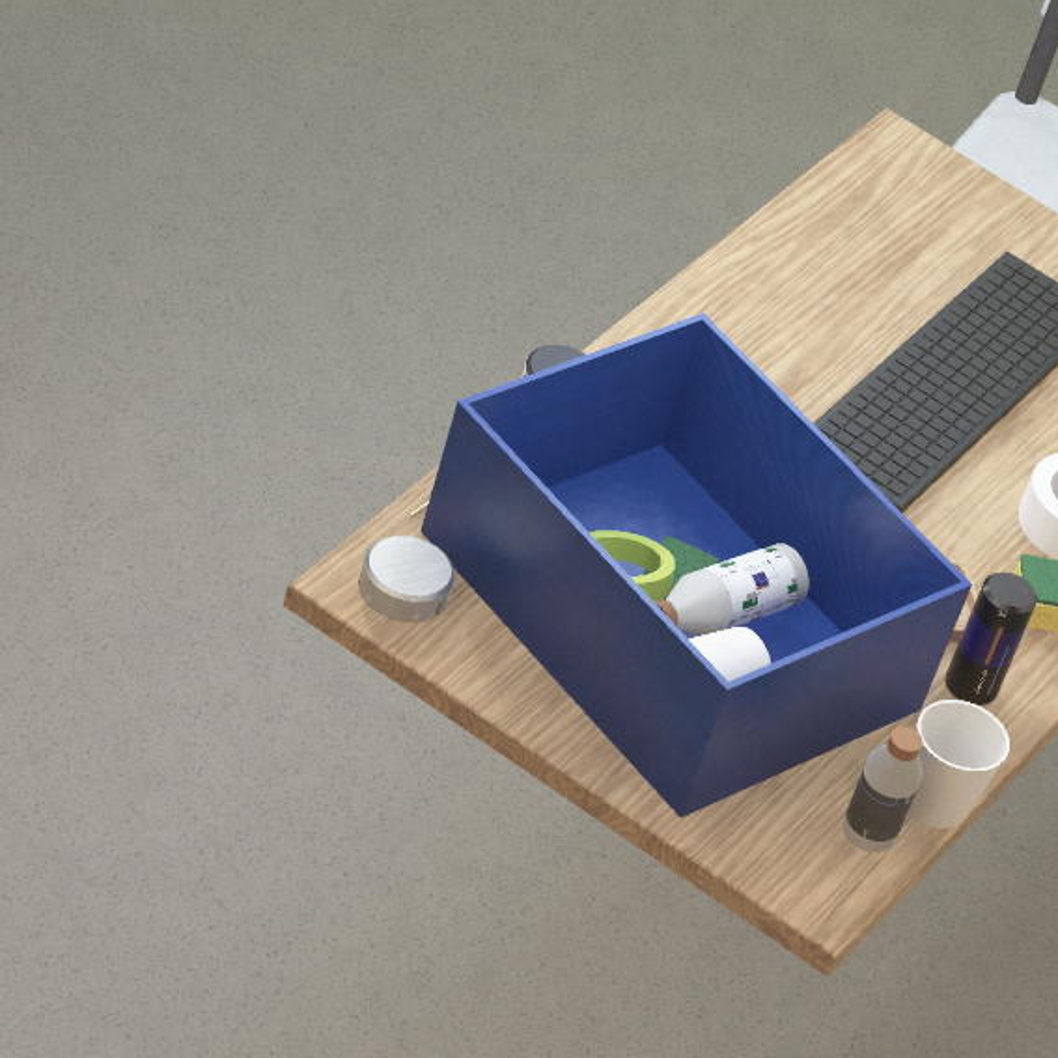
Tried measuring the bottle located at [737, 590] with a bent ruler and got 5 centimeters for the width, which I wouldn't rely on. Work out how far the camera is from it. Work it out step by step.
True span: about 5.9 cm
Edges: (722, 562), (742, 622)
Apparent span = sqrt((742 - 722)^2 + (622 - 562)^2) = 63 px
Focal length: about 4270 px
Depth = focal length * true span / apparent span = 4270 * 5.9 / 63 = 399.9 cm
